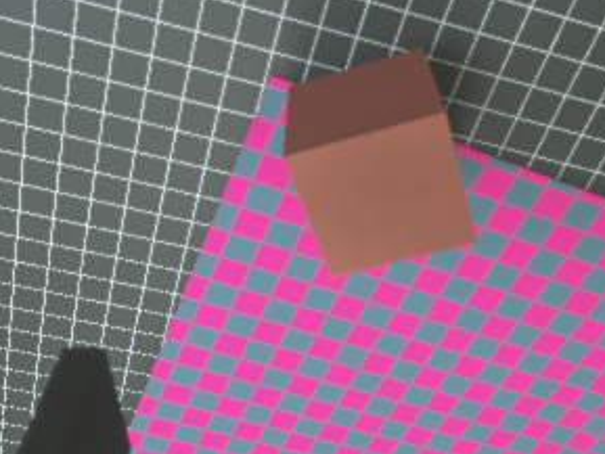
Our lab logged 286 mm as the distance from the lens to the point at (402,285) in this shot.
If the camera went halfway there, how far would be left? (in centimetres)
14.3

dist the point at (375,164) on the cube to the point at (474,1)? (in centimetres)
6.9

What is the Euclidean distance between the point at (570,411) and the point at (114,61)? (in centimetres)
26.1

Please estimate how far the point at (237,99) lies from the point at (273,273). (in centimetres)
7.8

